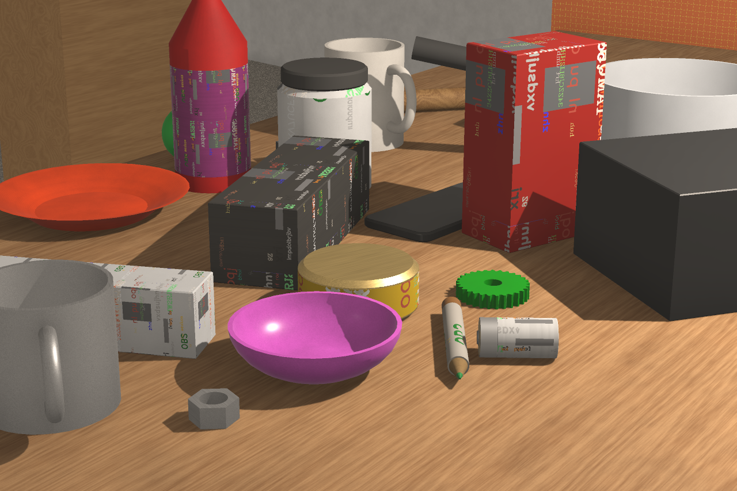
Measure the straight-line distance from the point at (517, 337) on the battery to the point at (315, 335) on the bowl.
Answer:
134 millimeters
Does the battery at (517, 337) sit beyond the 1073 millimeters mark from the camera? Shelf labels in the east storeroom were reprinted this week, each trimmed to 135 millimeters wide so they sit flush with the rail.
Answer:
No
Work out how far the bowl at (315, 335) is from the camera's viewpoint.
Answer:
875 millimeters
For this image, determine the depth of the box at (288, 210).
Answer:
951 millimeters
